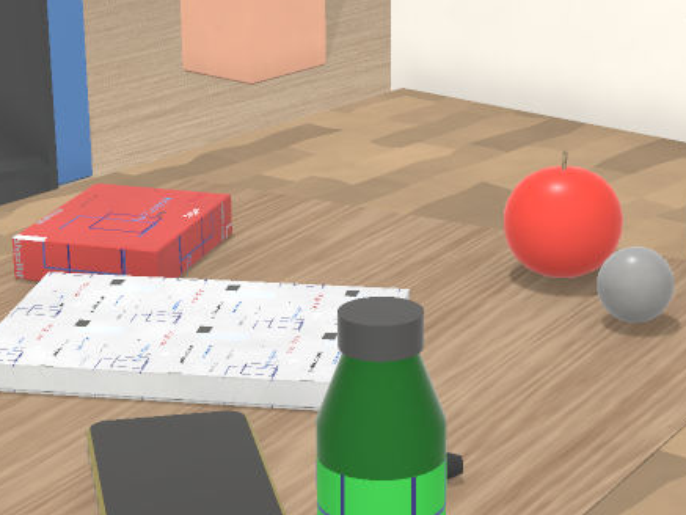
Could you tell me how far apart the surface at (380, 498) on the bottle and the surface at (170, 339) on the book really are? 33 centimeters
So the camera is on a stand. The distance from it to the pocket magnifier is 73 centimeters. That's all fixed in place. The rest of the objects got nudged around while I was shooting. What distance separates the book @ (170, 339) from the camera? 101.1 centimeters
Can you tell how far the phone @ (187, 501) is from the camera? 84.7 centimeters
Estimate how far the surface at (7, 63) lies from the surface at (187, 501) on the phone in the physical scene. 132.5 centimeters
